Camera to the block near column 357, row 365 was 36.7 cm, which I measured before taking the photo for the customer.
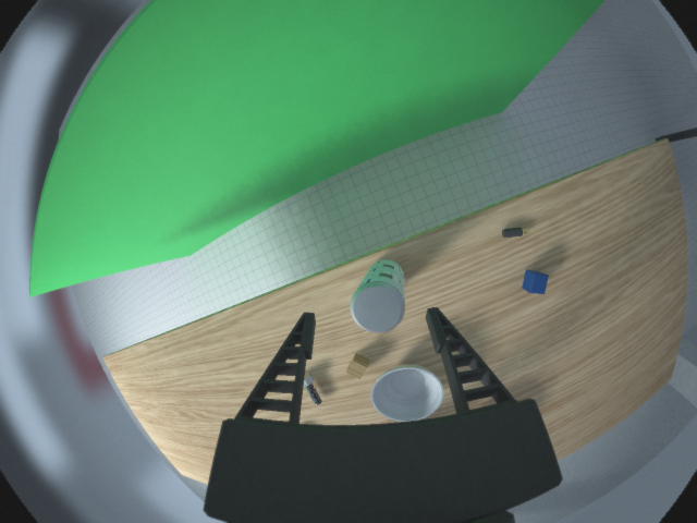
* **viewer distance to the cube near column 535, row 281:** 28.8 cm
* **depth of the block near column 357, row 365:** 36.7 cm
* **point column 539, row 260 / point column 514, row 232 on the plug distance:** 7 cm
